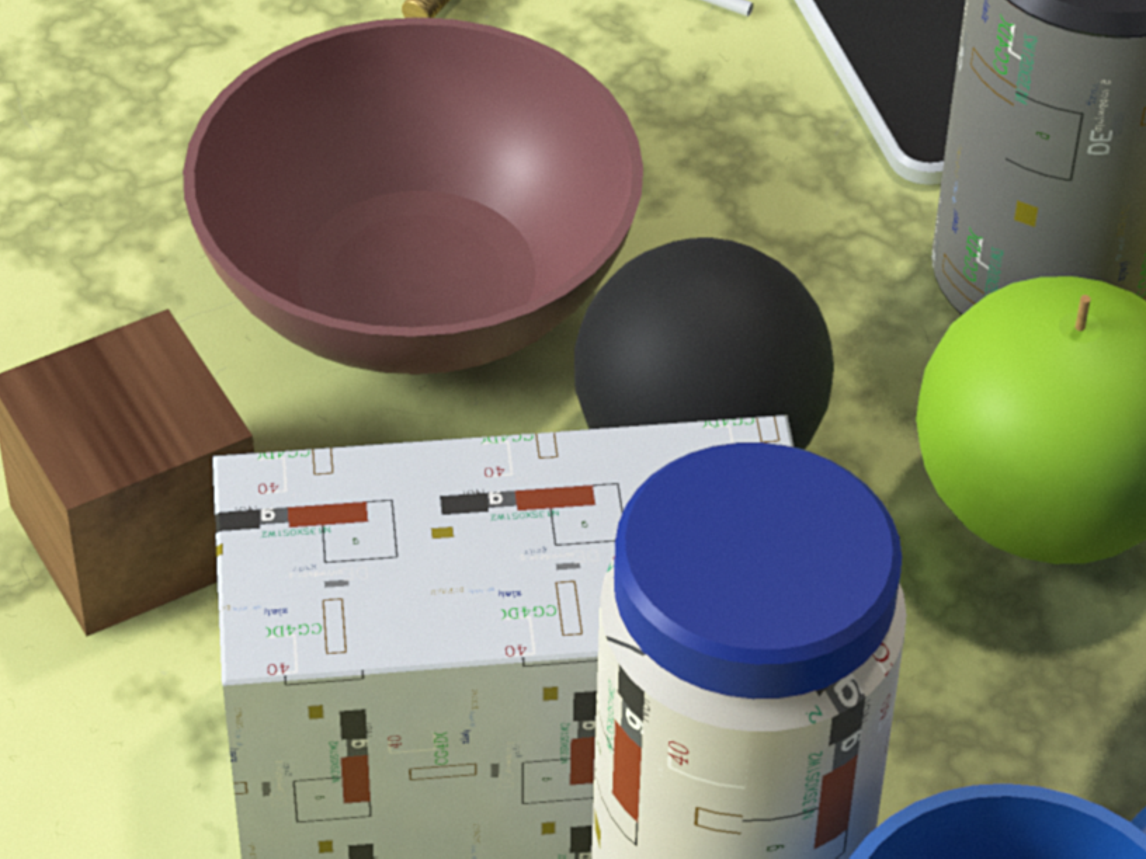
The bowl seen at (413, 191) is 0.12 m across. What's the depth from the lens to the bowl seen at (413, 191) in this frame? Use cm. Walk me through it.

True span: about 12.0 cm, as given
Opposite edges: (184, 195), (641, 195)
Apparent span = 641 - 184 = 457 px
Focal length: about 3190 px
Depth = focal length * true span / apparent span = 3190 * 12.0 / 457 = 83.8 cm
